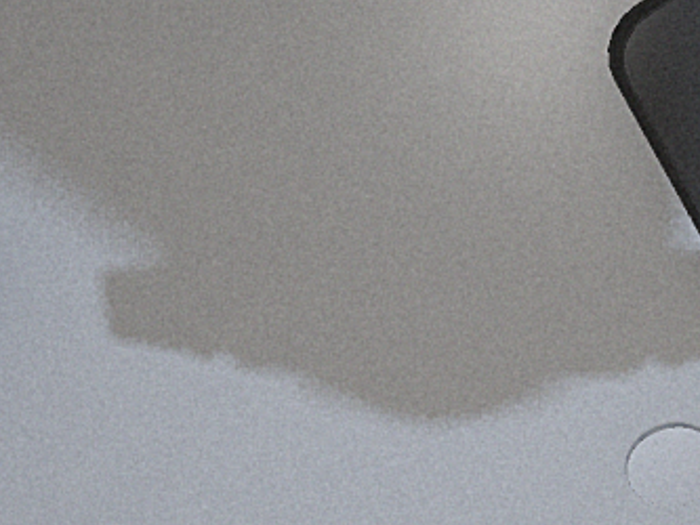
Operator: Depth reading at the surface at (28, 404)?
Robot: ~21cm
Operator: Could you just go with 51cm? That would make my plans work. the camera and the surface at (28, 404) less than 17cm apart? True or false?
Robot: false
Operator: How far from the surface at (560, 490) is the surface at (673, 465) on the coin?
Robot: ~3cm
